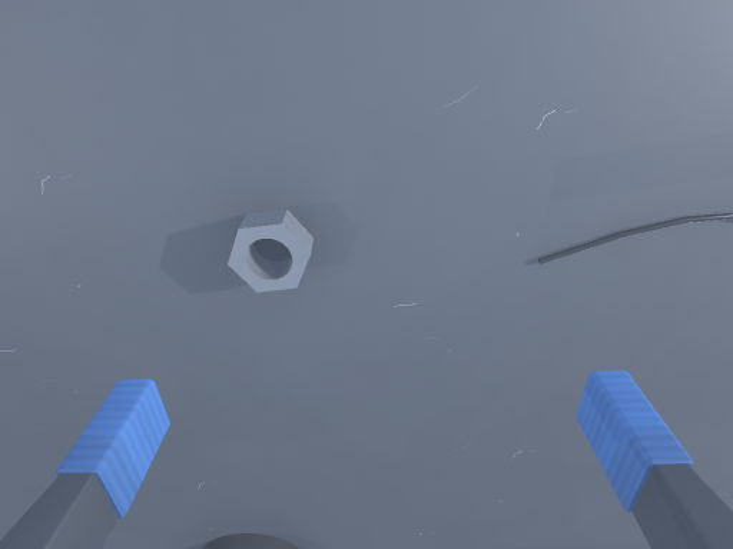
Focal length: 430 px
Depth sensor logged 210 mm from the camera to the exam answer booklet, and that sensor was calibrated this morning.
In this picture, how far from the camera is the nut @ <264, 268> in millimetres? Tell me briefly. Measured from the camera, the nut @ <264, 268> is 201 mm away.
